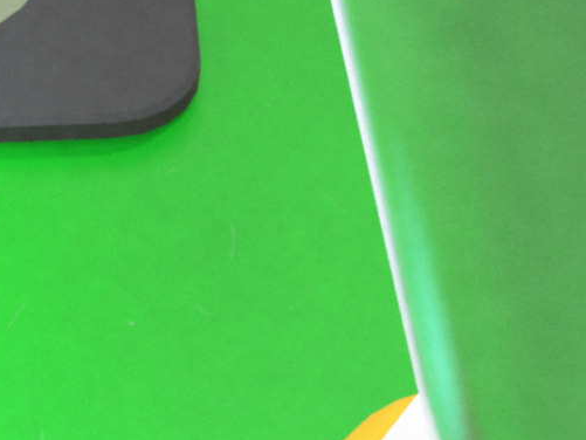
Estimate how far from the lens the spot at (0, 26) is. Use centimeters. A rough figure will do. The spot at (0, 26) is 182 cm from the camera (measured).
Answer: 182 cm
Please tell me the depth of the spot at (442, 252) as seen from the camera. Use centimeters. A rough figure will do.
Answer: 122 cm
